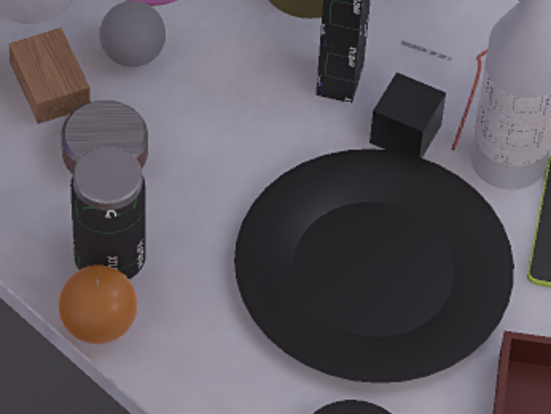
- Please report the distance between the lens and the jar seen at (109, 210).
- 2.41 metres.
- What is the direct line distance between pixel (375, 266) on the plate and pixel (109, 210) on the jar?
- 0.28 metres.
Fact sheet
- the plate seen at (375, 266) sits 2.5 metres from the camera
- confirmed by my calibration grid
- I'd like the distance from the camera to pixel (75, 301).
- 2.4 metres.
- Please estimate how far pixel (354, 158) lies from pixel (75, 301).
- 0.33 metres.
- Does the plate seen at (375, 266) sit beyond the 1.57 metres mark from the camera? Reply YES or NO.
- YES.
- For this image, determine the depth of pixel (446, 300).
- 2.48 metres.
